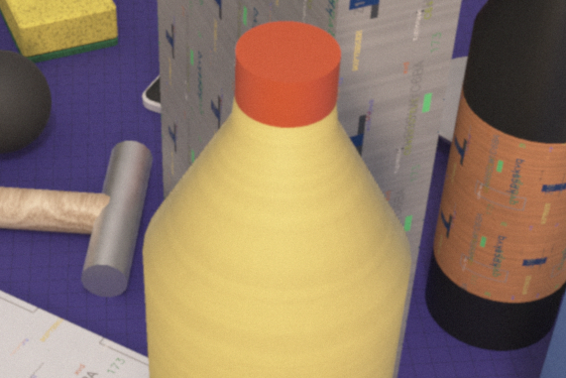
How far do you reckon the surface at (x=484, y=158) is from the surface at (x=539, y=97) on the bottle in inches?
2 in
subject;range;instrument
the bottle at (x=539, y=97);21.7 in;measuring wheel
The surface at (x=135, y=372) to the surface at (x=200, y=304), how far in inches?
10.8 in
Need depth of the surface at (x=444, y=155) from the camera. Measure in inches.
31.2 in
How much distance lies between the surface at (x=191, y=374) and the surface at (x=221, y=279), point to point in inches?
1.6 in
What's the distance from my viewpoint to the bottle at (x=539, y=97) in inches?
21.7 in
